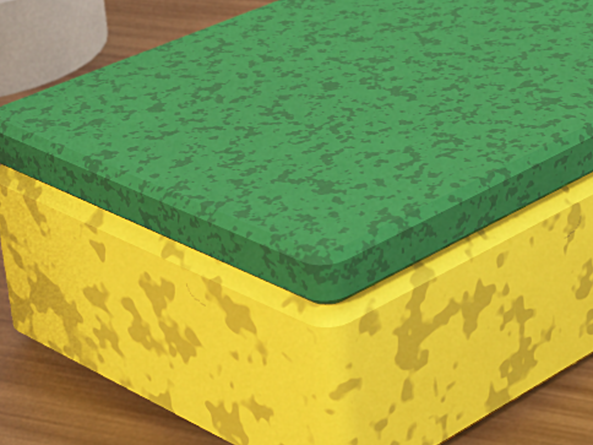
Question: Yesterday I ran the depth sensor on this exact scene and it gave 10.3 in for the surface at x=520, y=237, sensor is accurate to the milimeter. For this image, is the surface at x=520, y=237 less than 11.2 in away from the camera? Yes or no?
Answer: yes

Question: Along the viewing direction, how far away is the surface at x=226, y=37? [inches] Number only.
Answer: 11.9

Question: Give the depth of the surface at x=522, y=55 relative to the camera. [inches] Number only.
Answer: 11.4

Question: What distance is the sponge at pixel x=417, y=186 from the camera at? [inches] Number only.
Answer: 10

